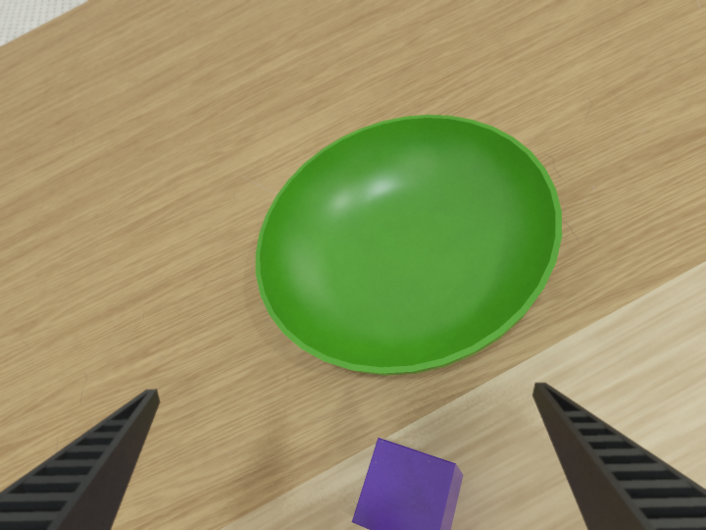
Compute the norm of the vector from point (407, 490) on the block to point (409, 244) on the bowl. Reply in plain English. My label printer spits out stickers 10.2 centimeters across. It comes to 15.3 centimeters.
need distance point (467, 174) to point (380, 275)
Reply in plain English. Approximately 8.7 centimeters.
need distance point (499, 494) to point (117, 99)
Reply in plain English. 54.5 centimeters or so.
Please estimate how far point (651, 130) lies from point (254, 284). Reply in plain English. About 28.5 centimeters.
